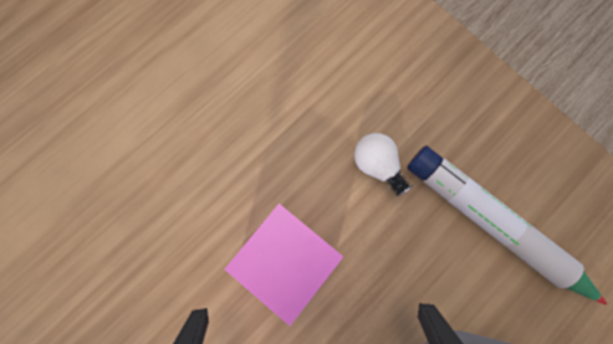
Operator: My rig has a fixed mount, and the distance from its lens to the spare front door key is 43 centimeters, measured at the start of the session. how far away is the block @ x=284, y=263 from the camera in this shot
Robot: About 18.1 centimeters
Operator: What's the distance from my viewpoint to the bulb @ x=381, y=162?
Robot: About 20.8 centimeters
